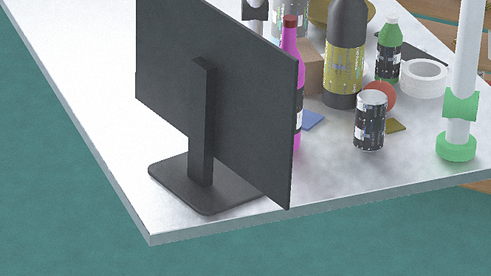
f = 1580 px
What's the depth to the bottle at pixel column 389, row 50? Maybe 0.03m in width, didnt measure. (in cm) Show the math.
Physical span: about 5.4 cm
Endpoints: (377, 47), (401, 49)
Span in the image = sqrt((401 - 377)^2 + (49 - 47)^2) = 24 px
Distance = focal length * physical span / span in the image = 1580 * 5.4 / 24 = 355.5 cm
